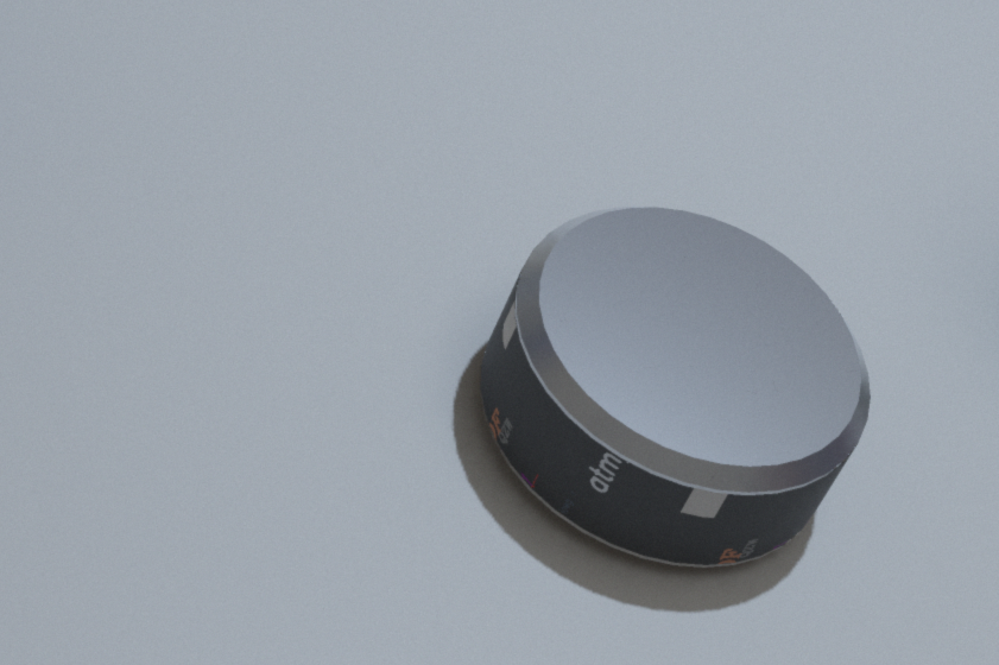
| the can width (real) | 83 mm |
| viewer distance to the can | 620 mm |
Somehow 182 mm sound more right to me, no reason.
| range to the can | 620 mm |
